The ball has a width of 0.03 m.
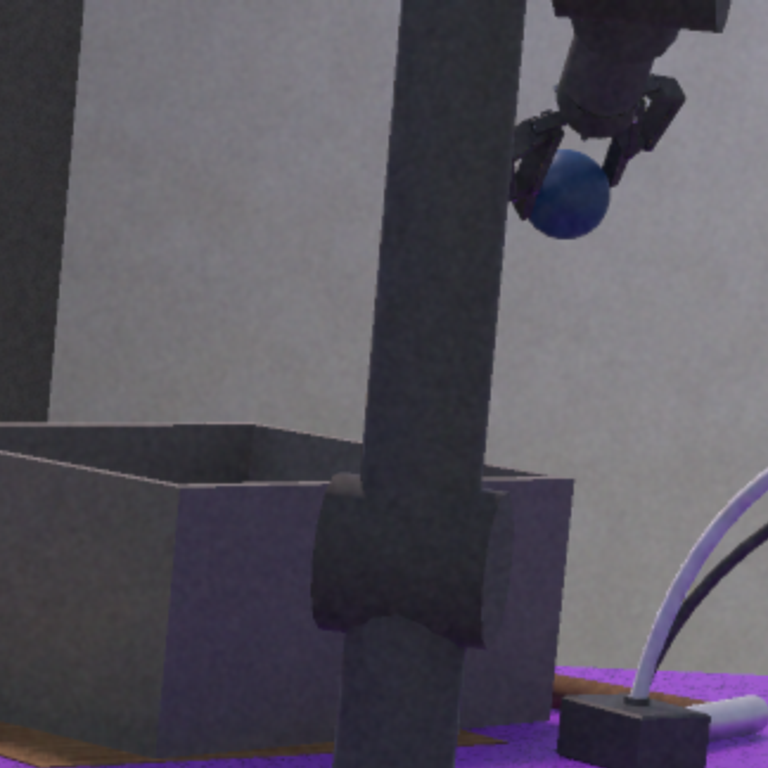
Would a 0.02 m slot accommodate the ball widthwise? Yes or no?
no
